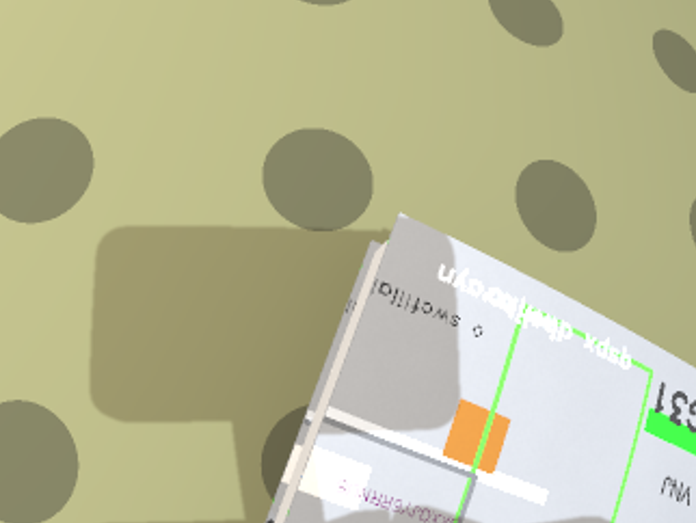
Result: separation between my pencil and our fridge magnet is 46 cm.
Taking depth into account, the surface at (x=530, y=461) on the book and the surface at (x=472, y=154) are 7.1 cm apart.
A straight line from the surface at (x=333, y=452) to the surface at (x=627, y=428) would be 6.1 cm long.
